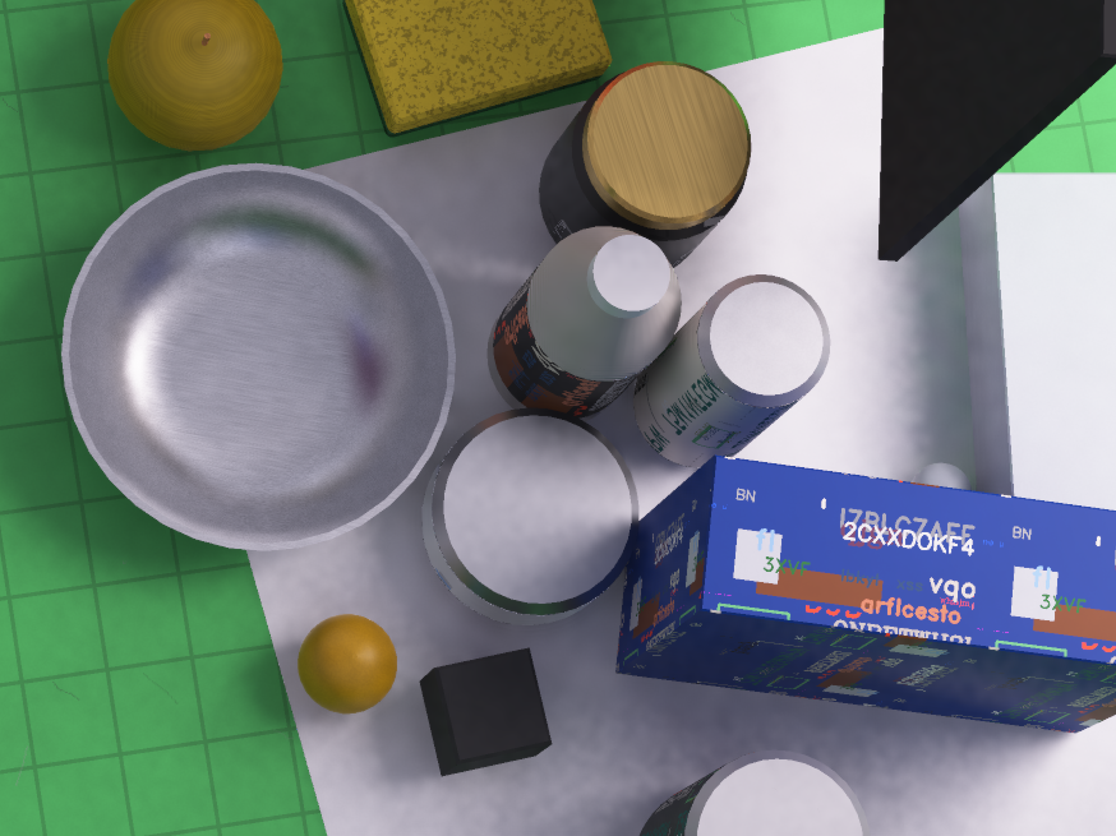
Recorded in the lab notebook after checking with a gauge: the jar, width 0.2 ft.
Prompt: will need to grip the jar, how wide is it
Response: 0.2 ft wide.

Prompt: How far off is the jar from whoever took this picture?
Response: That's 4.9 ft.

